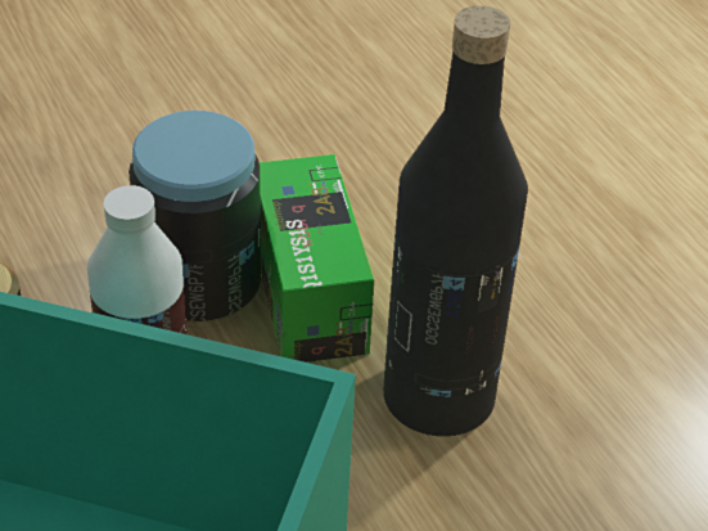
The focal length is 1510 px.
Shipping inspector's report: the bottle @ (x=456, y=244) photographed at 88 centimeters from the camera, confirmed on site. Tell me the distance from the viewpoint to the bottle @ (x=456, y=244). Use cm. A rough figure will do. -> Along the camera's viewing axis, the bottle @ (x=456, y=244) is 88 centimeters out.
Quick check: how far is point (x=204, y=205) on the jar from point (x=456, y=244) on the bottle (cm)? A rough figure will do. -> A straight line from point (x=204, y=205) on the jar to point (x=456, y=244) on the bottle would be 19 centimeters long.
